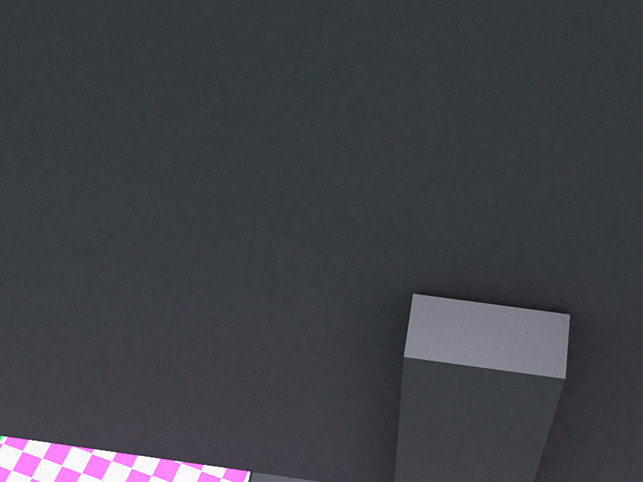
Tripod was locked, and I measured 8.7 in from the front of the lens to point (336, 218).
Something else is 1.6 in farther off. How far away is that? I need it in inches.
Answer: 10.3 in
